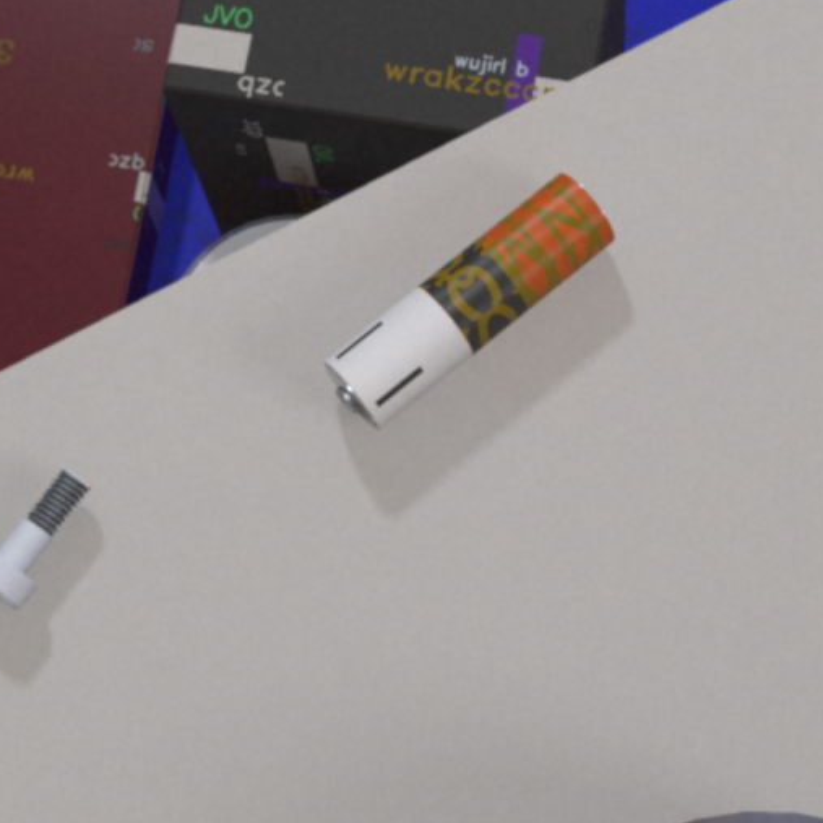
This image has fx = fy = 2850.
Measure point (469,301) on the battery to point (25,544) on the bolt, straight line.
Somewhere around 8 centimeters.

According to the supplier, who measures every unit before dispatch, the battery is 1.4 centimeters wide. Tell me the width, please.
1.4 centimeters wide.

